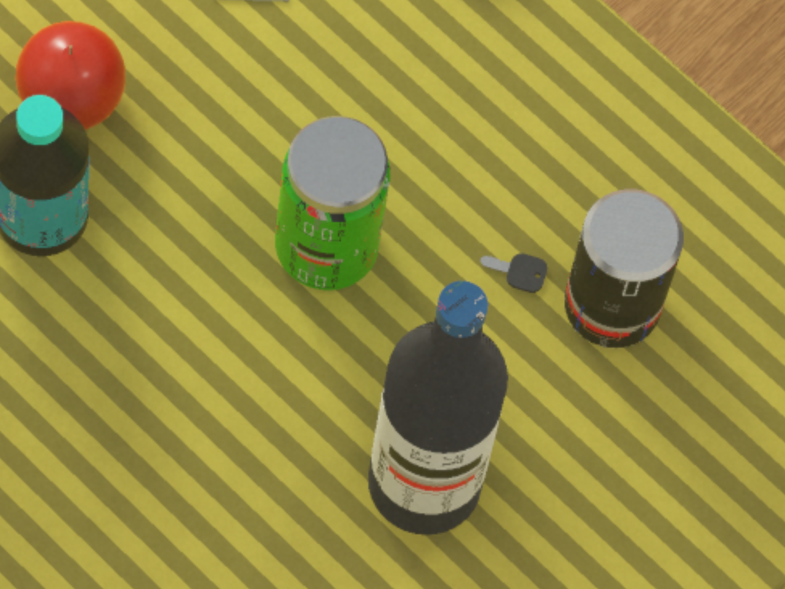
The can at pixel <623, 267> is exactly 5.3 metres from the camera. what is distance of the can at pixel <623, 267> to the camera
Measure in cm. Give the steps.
Depth = 530.0 cm (as stated)
No estimate is needed, so the answer is 530.0 cm.
